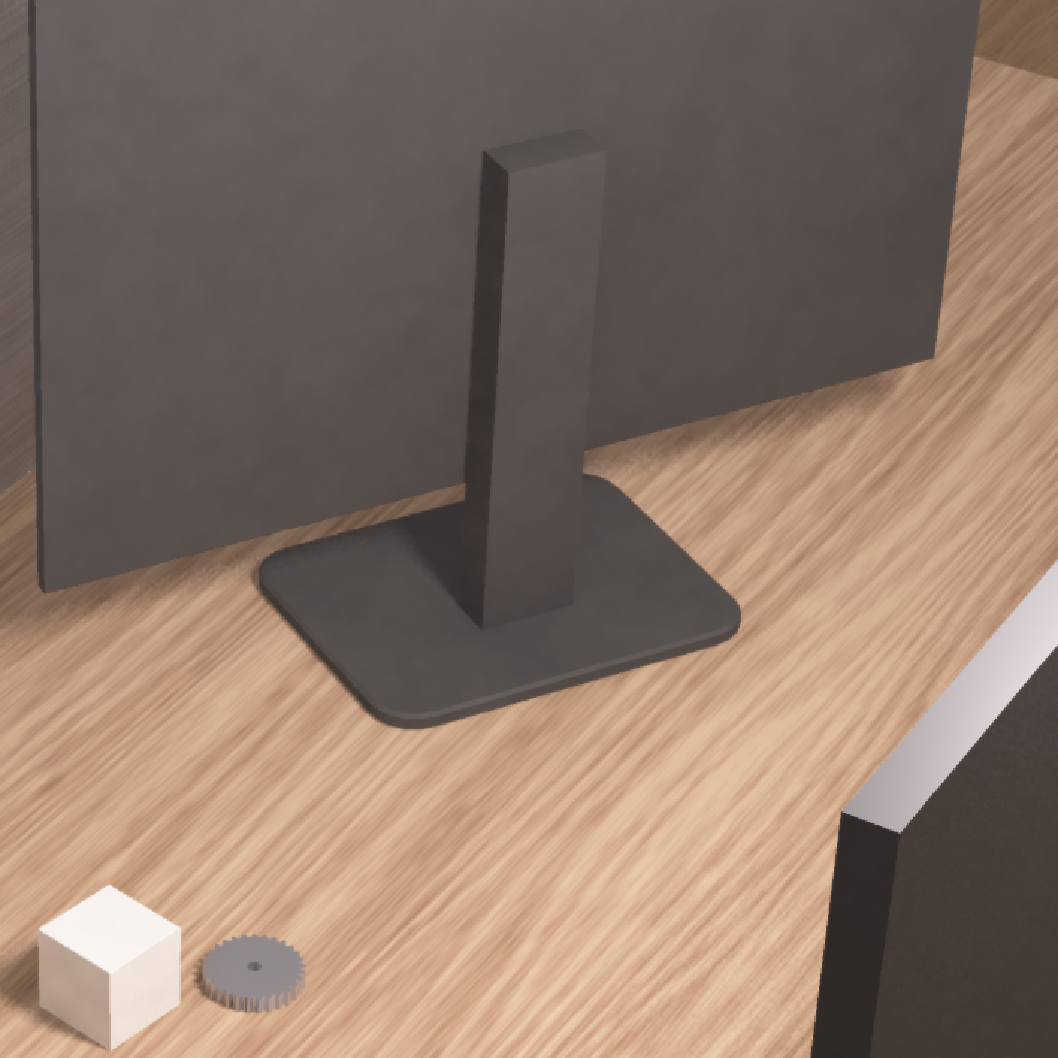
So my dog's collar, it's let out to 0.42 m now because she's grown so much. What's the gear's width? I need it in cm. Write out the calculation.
Distance from the camera: about 196.8 cm
Endpoints: (203, 967), (304, 980)
Size in pixels = sqrt((304 - 203)^2 + (980 - 967)^2) = 102 px
Focal length: about 4200 px
Actual size = distance from the camera * size in pixels / focal length = 196.8 * 102 / 4200 = 4.8 cm
